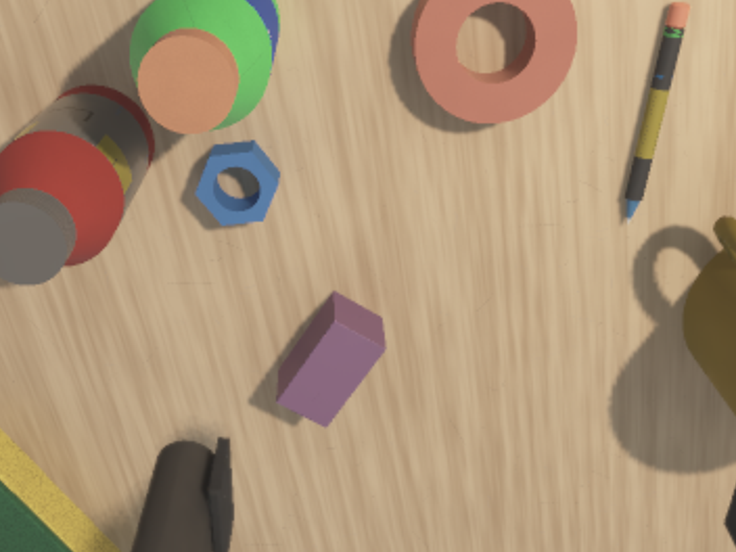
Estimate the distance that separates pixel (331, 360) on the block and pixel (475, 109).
approx. 130 millimetres

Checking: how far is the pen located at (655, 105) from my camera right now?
approx. 392 millimetres

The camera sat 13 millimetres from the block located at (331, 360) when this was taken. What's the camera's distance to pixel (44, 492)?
approx. 460 millimetres

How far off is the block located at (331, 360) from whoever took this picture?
It looks closer to 412 millimetres, so I'd double-check that 13 millimetres.

